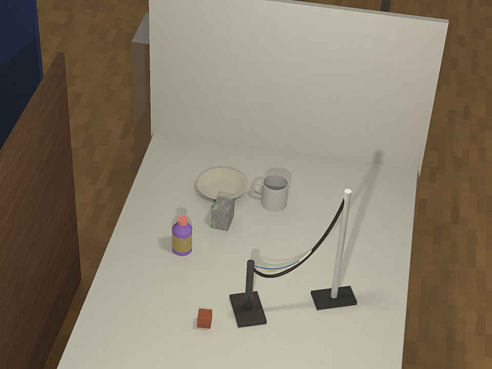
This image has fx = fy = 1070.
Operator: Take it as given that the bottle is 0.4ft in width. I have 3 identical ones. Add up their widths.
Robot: 1.2ft
